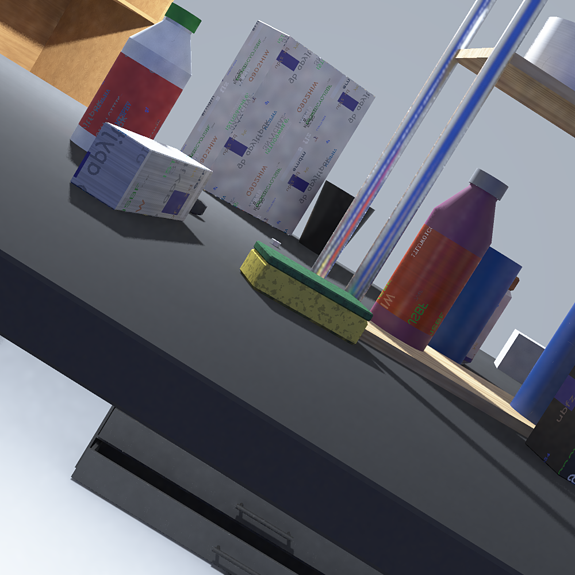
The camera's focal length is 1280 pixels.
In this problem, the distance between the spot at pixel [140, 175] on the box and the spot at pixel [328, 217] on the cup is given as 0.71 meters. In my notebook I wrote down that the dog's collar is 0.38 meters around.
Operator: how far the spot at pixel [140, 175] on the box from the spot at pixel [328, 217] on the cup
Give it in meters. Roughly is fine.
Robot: 0.71 meters
